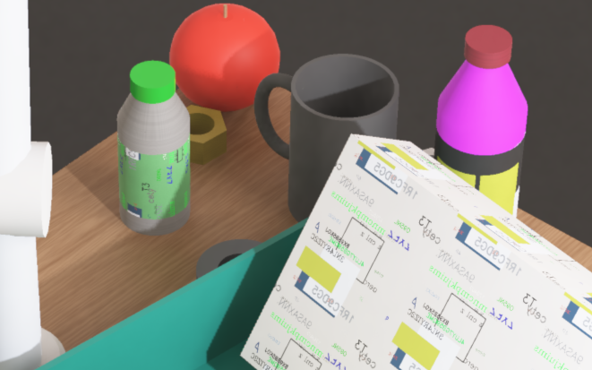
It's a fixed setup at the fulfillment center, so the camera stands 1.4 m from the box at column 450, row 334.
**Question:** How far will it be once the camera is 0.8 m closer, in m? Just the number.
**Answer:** 0.6

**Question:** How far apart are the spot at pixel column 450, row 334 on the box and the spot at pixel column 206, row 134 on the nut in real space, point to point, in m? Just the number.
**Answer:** 0.34

